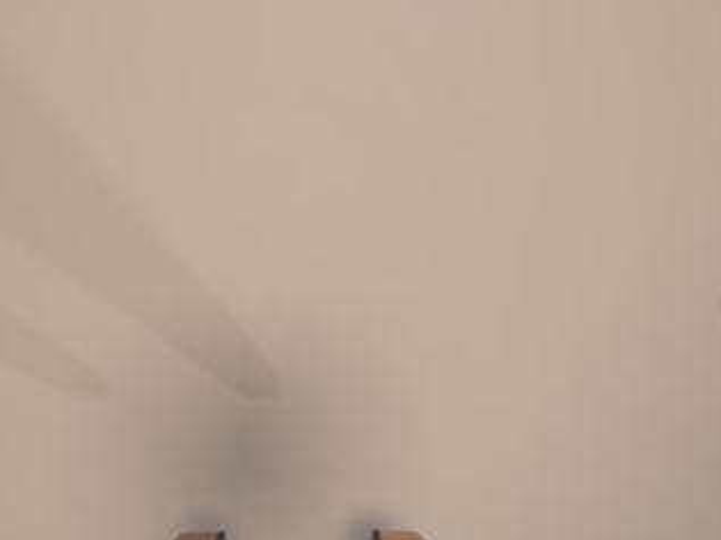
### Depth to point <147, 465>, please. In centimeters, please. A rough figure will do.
14 cm

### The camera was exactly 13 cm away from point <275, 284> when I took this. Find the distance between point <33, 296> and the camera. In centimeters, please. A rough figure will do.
13 cm

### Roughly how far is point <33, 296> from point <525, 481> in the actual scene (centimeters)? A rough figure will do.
11 cm

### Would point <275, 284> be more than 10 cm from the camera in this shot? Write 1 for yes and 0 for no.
1

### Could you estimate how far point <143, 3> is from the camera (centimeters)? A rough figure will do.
11 cm

